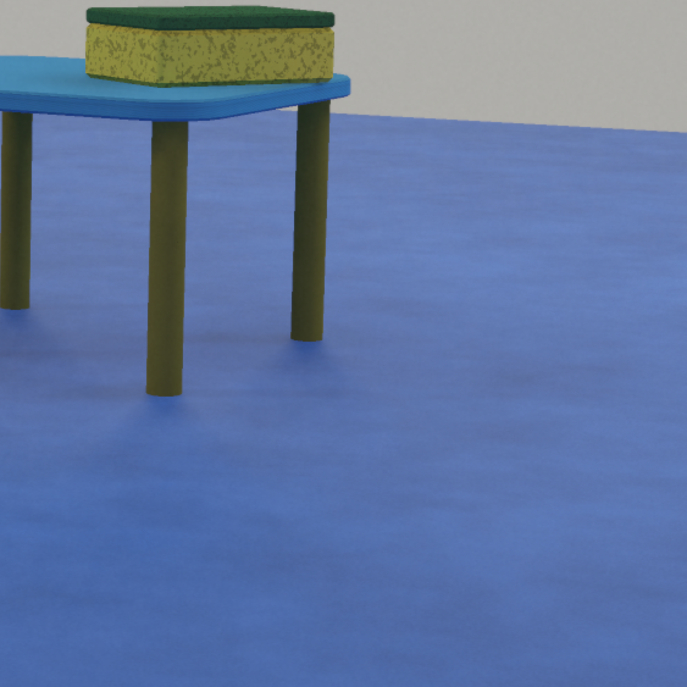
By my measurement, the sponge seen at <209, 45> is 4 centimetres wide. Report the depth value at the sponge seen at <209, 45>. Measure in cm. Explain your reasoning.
Actual size = 4.0 cm (as stated)
Edges: (210, 6), (210, 86)
Apparent size = 86 − 6 = 80 px
Focal length ≈ 2580 px
Distance from the camera = focal length × actual size / apparent size = 2580 × 4.0 / 80 = 129.0 cm
